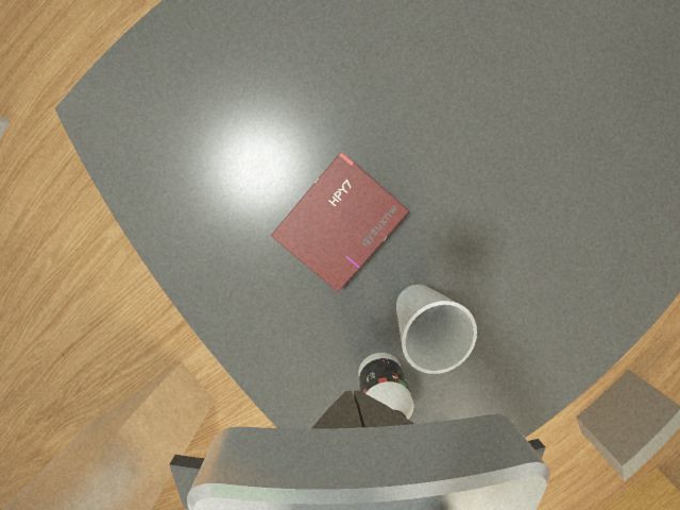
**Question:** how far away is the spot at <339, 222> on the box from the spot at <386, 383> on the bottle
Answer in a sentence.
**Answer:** My estimate is 164 millimetres.

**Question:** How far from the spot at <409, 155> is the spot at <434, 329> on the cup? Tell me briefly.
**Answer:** Roughly 187 millimetres in a straight line.

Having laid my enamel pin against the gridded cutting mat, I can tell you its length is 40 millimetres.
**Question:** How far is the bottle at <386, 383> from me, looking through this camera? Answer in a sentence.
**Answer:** That's 324 millimetres.

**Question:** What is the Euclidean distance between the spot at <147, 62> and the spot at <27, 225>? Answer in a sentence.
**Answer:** They're about 1497 millimetres apart.

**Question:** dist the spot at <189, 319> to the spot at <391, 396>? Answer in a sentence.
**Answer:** It comes to 248 millimetres.

